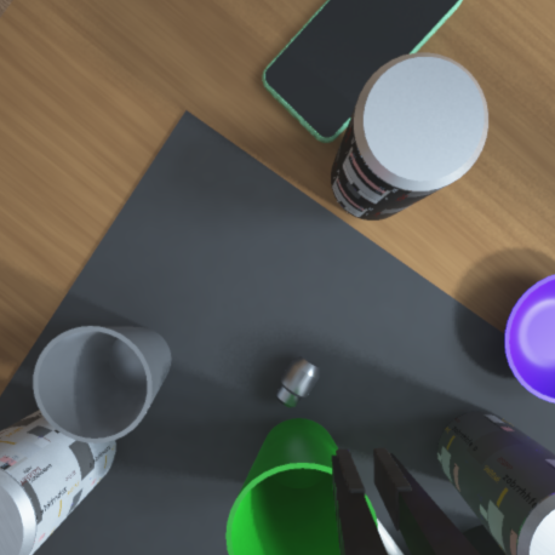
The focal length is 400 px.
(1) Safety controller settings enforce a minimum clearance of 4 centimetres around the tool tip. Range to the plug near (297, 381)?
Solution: Approximately 29.2 centimetres
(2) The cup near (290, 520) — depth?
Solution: Approximately 27.8 centimetres
